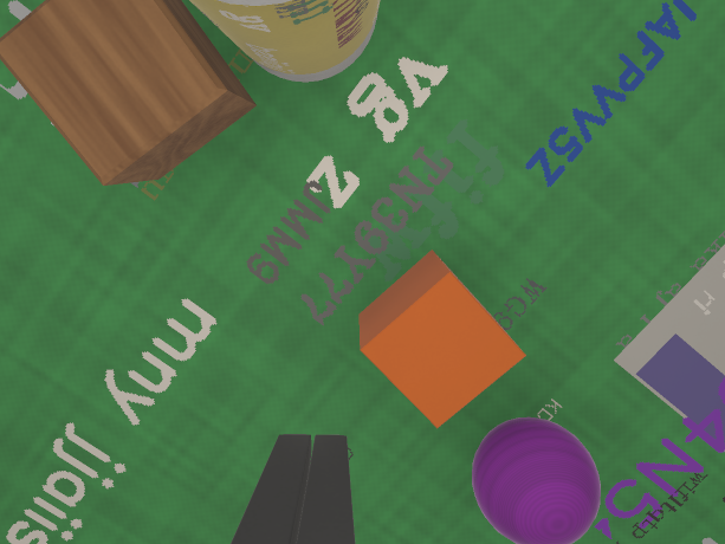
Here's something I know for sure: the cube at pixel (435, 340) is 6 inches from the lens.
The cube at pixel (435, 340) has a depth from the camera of 6 inches.
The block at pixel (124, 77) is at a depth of 5 inches.
